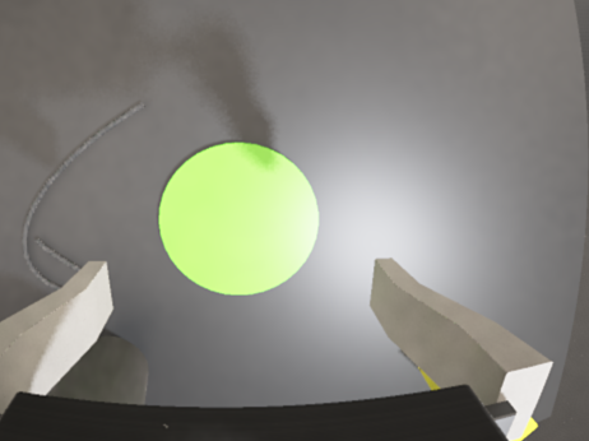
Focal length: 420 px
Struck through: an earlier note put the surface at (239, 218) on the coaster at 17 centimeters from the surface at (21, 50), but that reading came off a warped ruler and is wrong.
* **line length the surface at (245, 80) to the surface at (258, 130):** 3 centimeters
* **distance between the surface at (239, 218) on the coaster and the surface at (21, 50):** 18 centimeters
